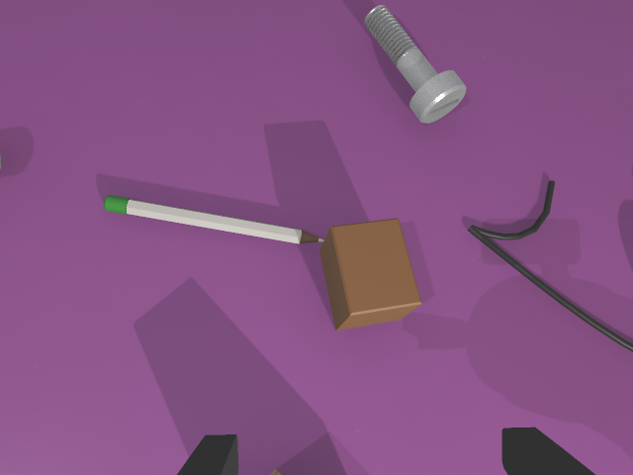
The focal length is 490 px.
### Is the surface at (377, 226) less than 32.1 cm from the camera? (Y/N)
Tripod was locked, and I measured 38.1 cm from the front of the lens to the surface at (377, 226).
N

